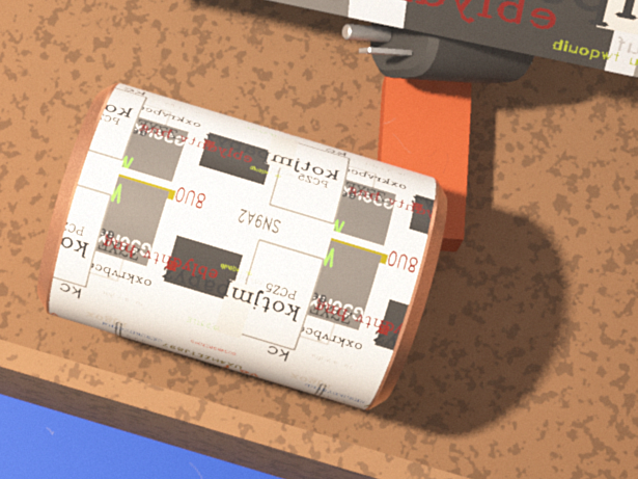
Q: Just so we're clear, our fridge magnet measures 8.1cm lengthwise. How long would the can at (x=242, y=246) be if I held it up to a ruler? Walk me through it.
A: Distance from the camera ≈ 45.9 cm
Endpoints: (59, 191), (425, 301)
Size in pixels = √((425 − 59)² + (301 − 191)²) = 382 px
Focal length ≈ 1600 px
Real size = distance from the camera × size in pixels / focal length = 45.9 × 382 / 1600 = 11.0 cm
